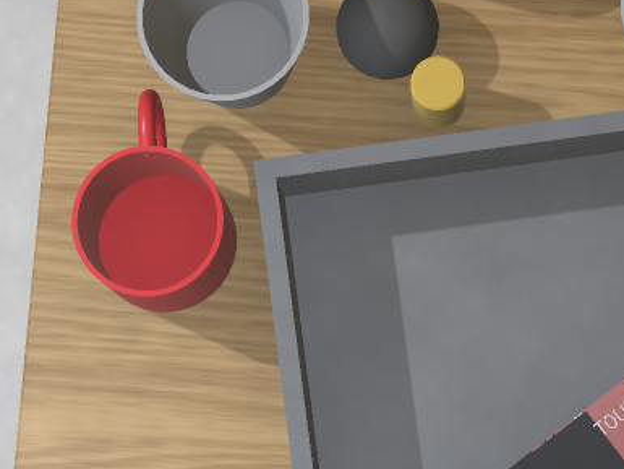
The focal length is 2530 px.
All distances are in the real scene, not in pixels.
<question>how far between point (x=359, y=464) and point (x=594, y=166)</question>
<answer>0.21 m.</answer>
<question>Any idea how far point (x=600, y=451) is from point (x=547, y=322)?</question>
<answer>0.08 m.</answer>
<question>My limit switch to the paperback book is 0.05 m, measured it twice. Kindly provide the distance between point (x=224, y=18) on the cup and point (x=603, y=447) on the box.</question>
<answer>0.32 m.</answer>
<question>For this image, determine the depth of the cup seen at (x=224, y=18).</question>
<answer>1.42 m.</answer>
